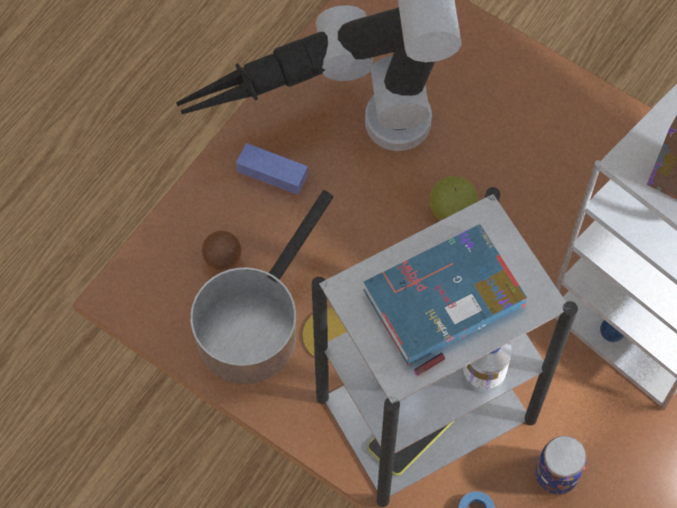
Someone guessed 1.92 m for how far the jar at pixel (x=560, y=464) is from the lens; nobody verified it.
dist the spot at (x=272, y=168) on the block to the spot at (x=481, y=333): 0.72 m
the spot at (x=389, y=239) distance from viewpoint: 2.65 m
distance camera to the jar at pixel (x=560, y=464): 2.38 m
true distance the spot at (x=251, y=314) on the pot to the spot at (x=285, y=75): 0.41 m
